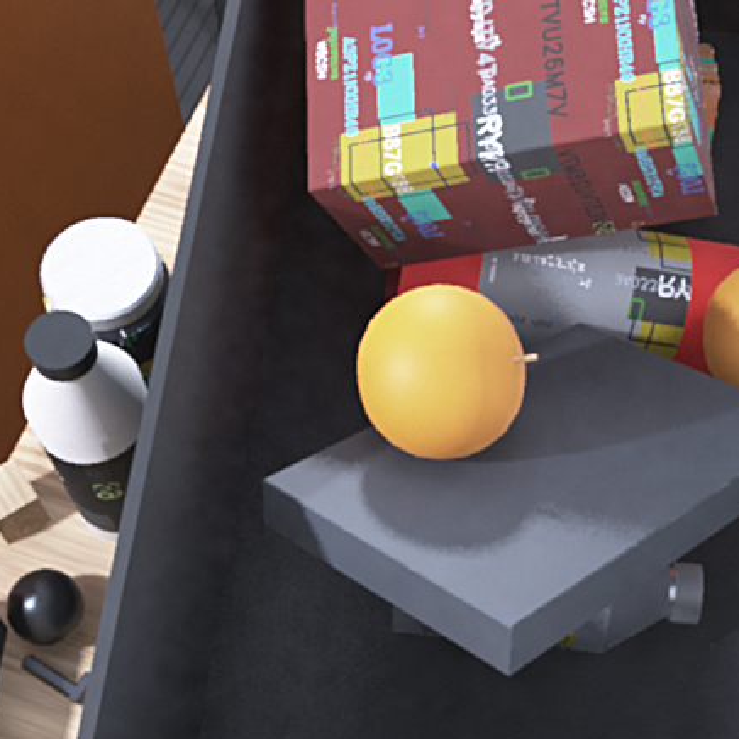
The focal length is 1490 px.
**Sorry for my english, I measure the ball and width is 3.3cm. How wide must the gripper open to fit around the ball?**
3.3cm

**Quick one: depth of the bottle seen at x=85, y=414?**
58.3cm

